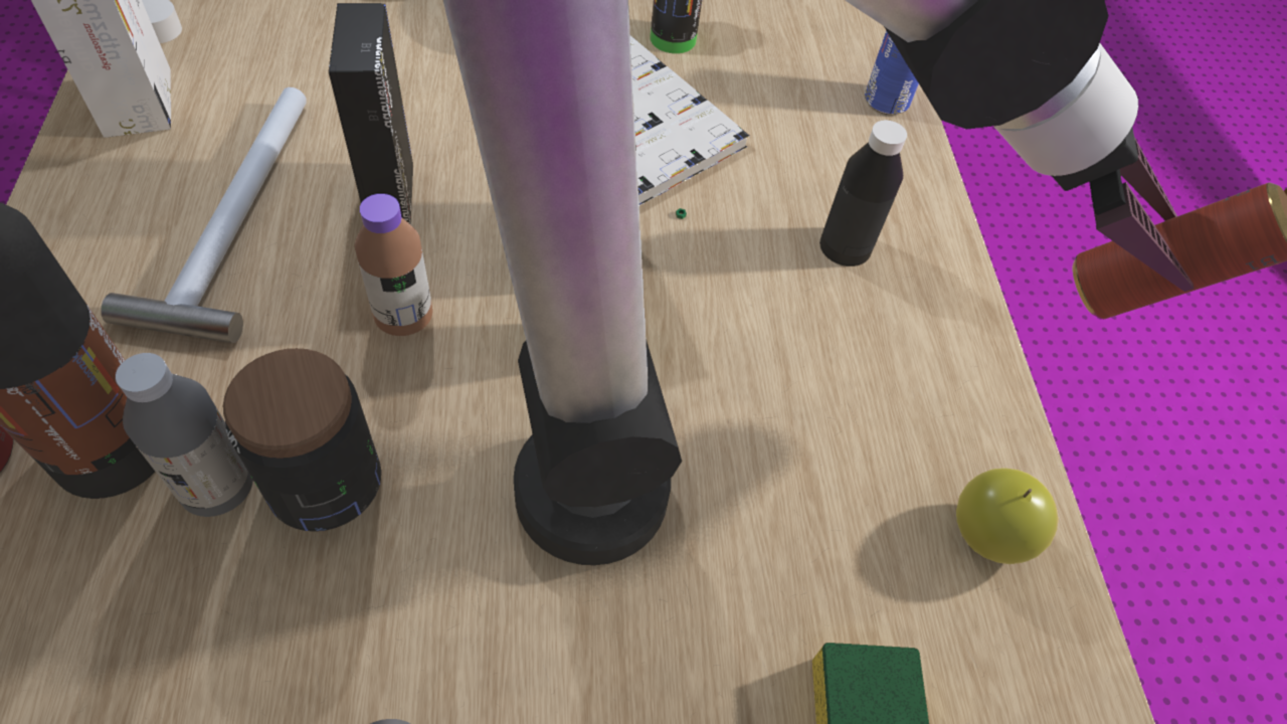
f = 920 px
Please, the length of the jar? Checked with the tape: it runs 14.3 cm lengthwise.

14.3 cm

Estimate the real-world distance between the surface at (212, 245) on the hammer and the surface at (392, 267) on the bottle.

20.6 cm

